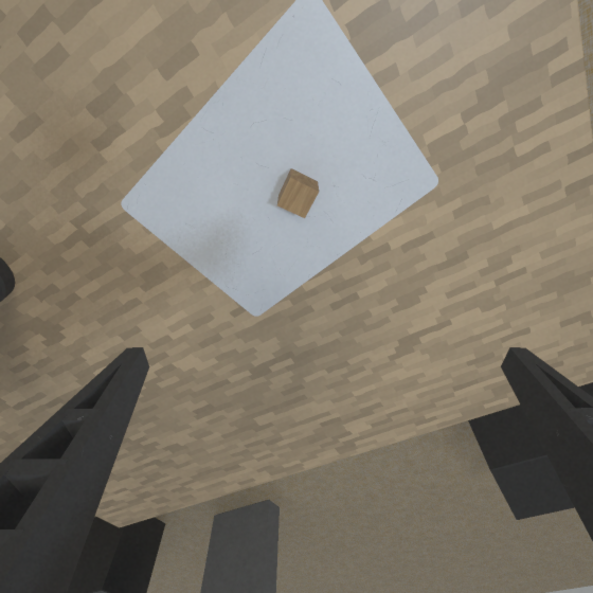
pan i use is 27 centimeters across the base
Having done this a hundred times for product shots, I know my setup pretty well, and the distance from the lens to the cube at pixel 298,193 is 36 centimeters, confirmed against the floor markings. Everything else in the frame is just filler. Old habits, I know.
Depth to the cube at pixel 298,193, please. 36 centimeters
